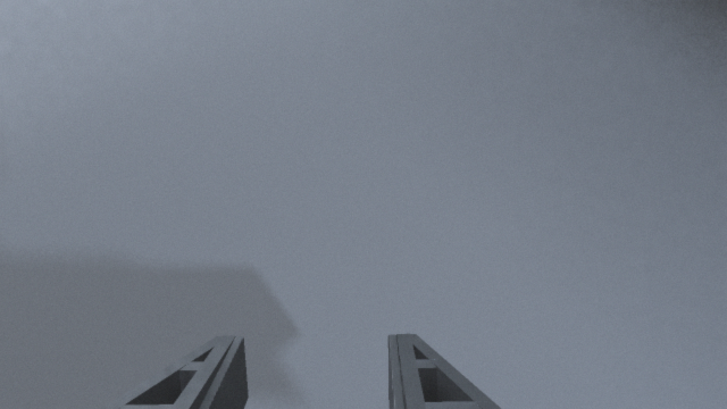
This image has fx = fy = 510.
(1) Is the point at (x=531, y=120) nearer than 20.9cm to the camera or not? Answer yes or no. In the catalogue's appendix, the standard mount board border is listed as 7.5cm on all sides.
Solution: yes
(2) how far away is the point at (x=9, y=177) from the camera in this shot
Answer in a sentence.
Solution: Its depth is about 18cm.
